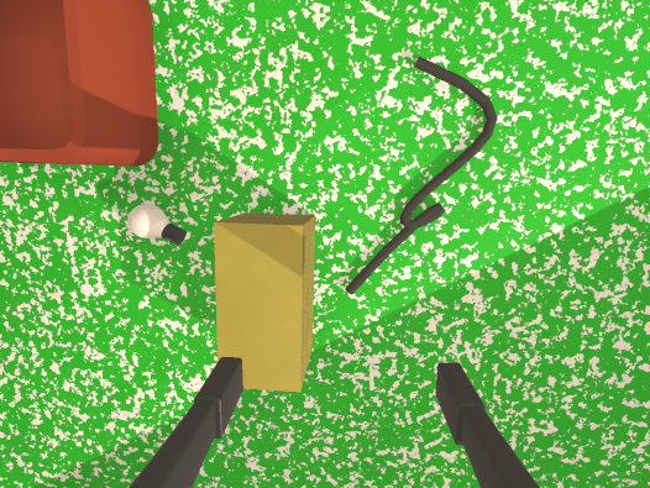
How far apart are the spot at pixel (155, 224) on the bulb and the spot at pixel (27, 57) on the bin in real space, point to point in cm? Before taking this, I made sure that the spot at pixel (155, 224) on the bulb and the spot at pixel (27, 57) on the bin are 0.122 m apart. 12.2 cm
